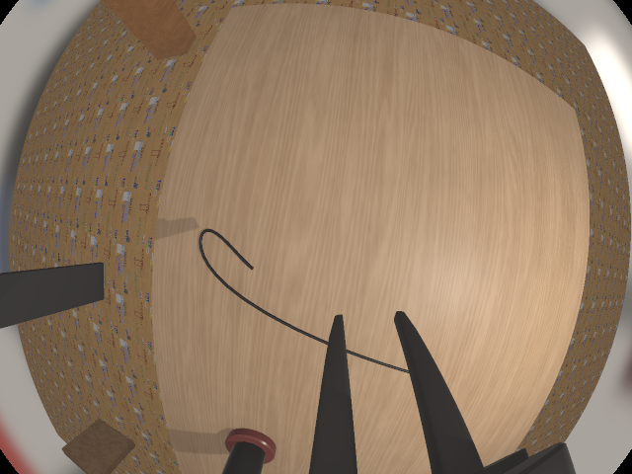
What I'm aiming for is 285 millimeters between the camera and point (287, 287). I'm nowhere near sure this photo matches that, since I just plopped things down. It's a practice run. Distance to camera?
295 millimeters.

